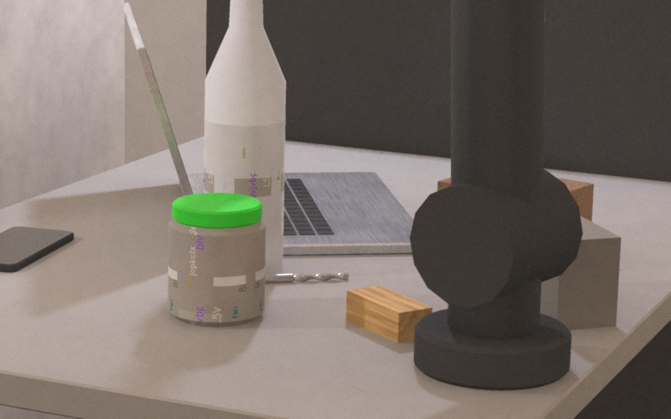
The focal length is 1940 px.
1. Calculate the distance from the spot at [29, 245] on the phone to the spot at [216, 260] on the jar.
0.32 metres.
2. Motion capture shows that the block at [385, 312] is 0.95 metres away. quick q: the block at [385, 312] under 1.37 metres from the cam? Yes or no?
Yes.
